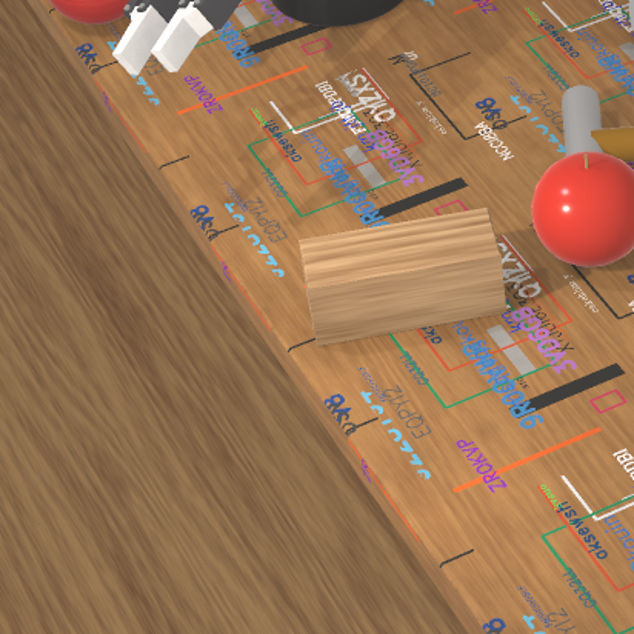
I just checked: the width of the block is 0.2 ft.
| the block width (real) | 0.2 ft |
